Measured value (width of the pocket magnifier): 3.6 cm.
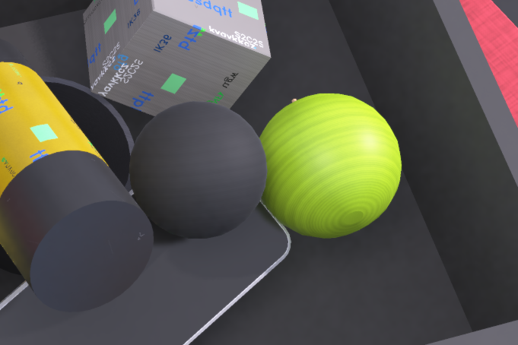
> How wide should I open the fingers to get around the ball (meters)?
0.07 m
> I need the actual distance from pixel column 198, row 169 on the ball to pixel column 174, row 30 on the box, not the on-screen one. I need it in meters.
0.09 m
